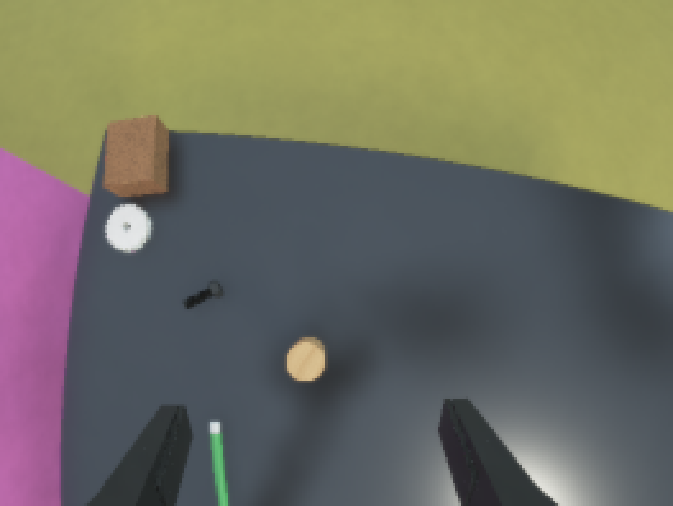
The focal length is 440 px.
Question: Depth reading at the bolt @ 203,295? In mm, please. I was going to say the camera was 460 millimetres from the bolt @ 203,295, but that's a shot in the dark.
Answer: 393 millimetres.

